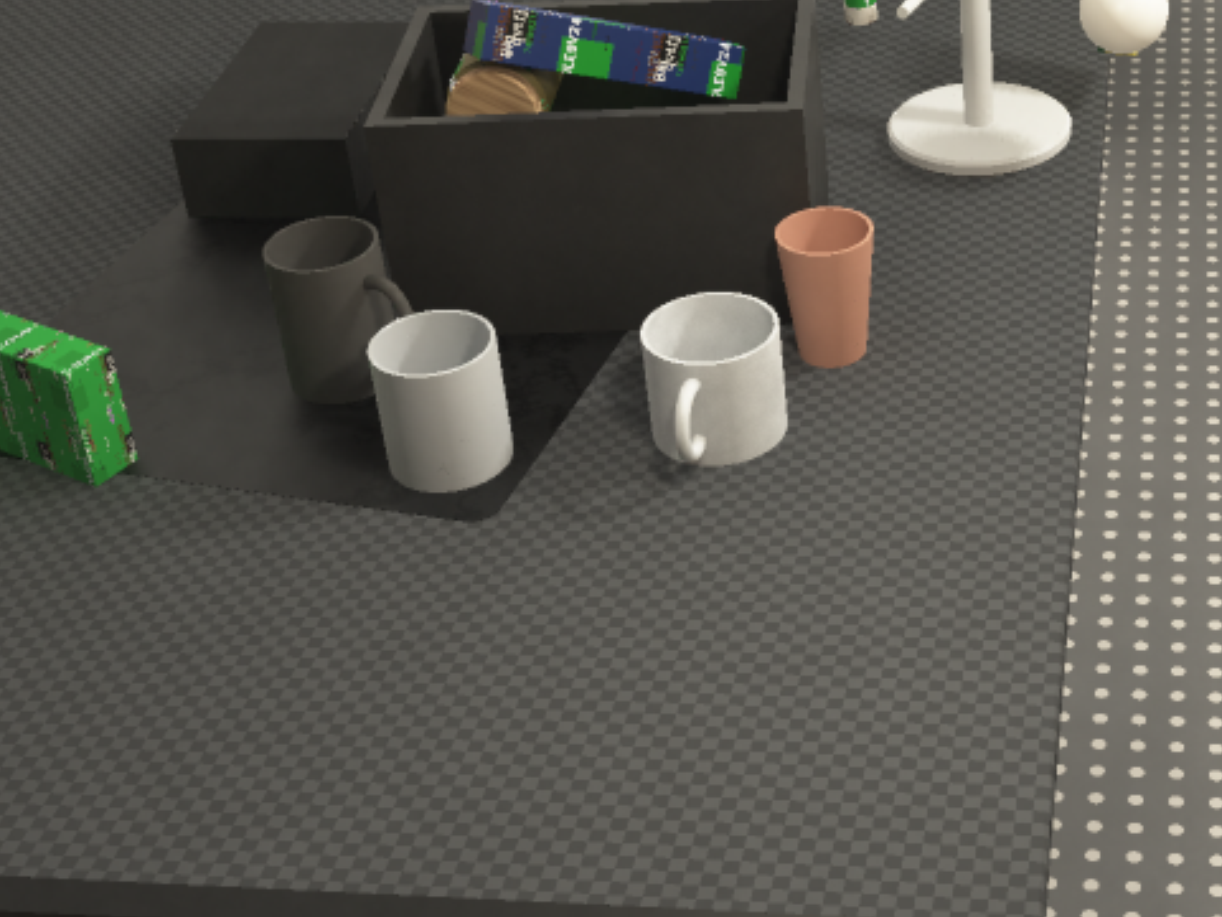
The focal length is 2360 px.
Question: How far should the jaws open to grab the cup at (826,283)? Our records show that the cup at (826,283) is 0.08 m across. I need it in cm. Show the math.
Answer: Real span ≈ 8.0 cm (your figure)
No estimate is needed, so the answer is 8.0 cm.
